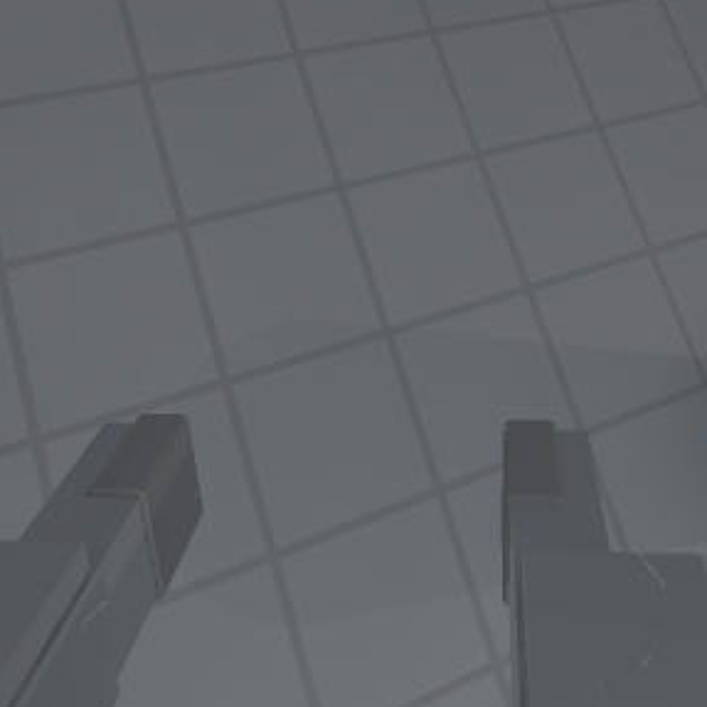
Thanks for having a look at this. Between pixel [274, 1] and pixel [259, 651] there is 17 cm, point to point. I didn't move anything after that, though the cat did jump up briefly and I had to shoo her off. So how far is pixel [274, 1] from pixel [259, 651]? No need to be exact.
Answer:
17 cm.
